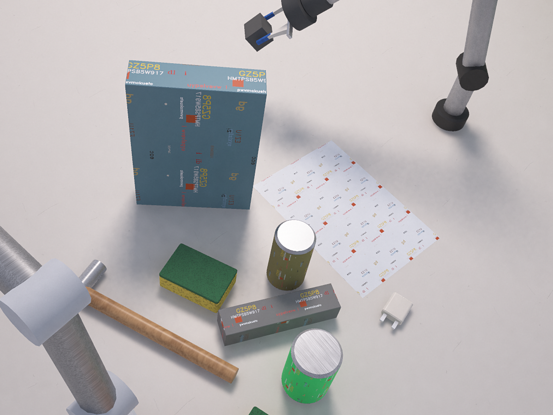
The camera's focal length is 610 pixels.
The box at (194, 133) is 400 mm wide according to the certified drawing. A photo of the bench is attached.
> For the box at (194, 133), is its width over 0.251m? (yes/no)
yes
